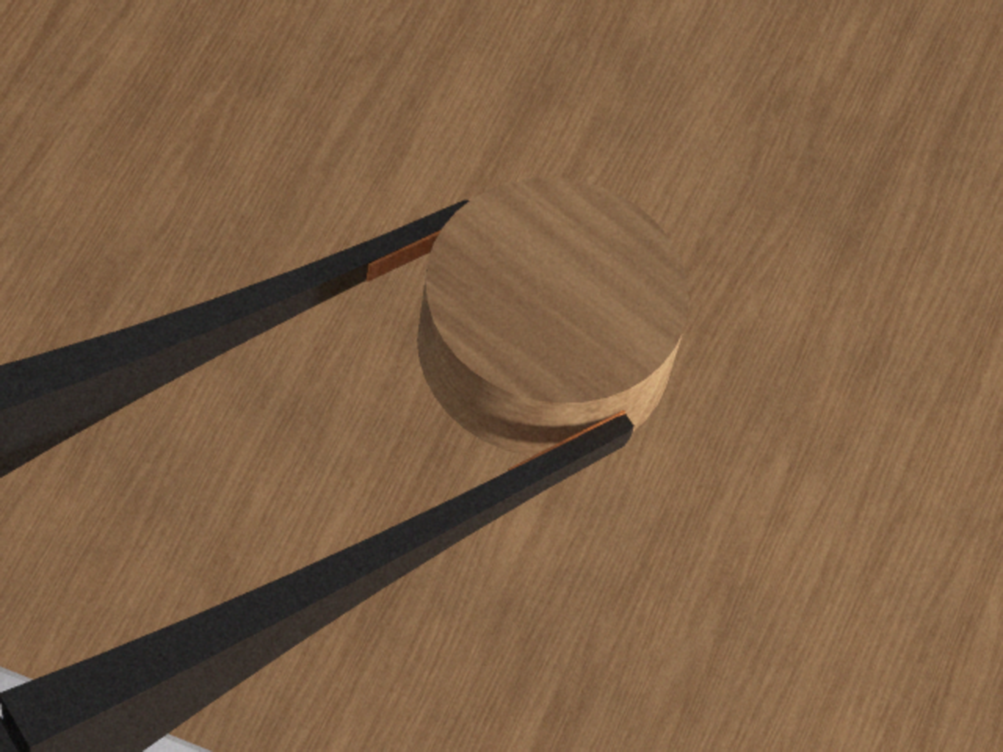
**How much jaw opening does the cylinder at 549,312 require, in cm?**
4.6 cm

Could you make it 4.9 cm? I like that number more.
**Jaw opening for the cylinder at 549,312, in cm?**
4.6 cm

